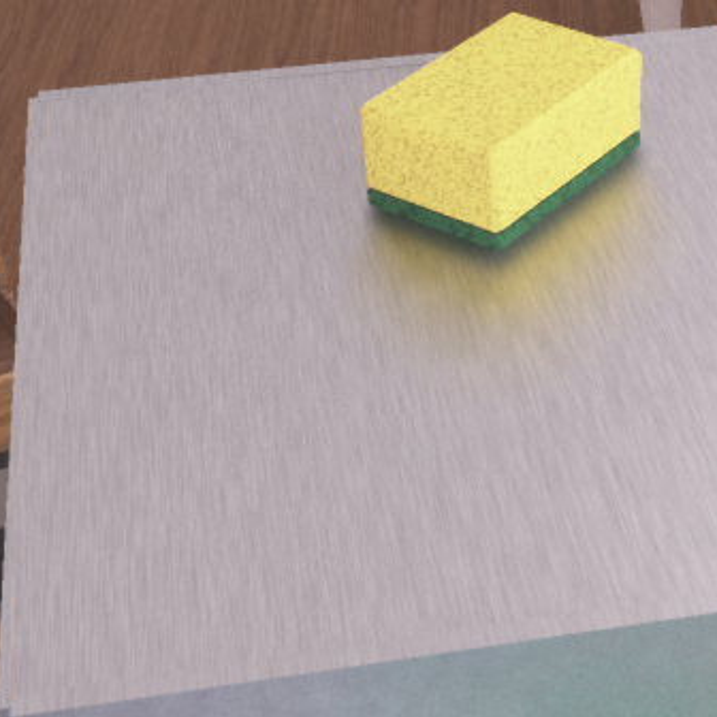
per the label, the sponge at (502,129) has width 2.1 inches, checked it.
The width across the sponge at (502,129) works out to 2.1 inches.
